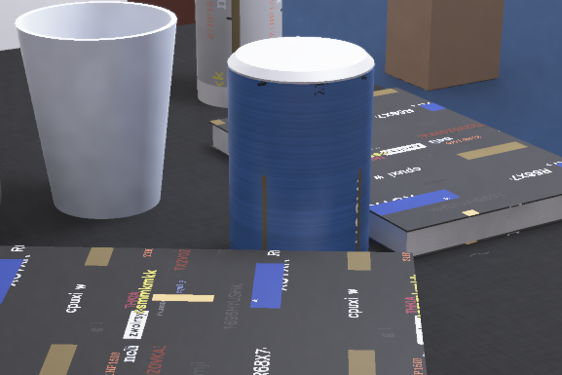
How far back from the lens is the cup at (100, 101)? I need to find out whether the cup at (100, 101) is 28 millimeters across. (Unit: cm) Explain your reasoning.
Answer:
Actual size ≈ 7.4 cm
Endpoints: (34, 110), (168, 110)
Size in pixels = 168 - 34 = 134 px
Focal length ≈ 1380 px
Depth = focal length * actual size / size in pixels = 1380 * 7.4 / 134 = 76.2 cm
